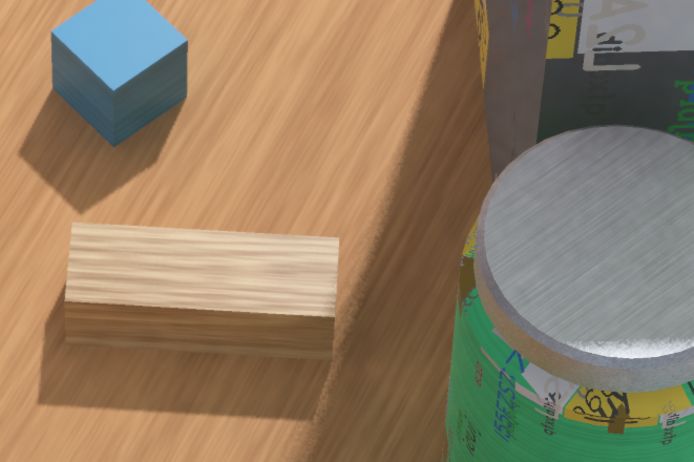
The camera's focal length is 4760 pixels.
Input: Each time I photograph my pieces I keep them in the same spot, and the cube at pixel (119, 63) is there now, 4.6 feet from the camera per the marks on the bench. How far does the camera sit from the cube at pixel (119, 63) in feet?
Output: I'll go with the given 4.6 feet.
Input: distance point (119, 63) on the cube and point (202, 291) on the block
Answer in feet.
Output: Straight line: 0.3 feet.
